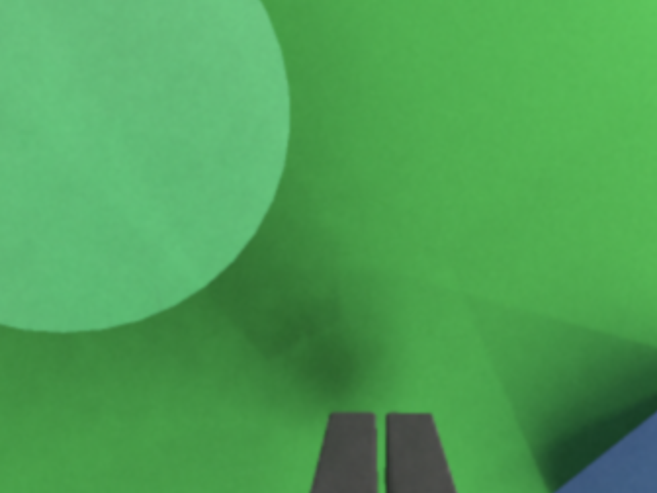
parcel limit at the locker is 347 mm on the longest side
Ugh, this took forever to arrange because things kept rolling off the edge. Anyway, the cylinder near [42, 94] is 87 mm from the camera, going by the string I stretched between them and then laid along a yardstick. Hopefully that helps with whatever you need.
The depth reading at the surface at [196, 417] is 135 mm.
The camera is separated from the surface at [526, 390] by 146 mm.
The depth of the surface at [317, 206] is 129 mm.
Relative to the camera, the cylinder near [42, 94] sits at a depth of 87 mm.
